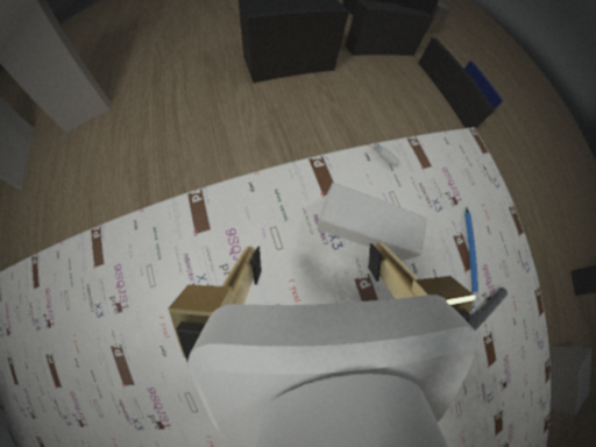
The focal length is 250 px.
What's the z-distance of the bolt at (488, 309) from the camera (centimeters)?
The distance between the lens and the bolt at (488, 309) is 23.7 cm.
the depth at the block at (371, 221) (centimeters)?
The distance from the camera to the block at (371, 221) is 24 cm.
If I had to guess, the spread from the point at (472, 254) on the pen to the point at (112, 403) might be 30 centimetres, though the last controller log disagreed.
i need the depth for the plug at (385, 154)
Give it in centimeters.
The distance between the lens and the plug at (385, 154) is 29.3 cm.
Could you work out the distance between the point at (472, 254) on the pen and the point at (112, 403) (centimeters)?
The 3D distance between the point at (472, 254) on the pen and the point at (112, 403) comes to 50 cm.
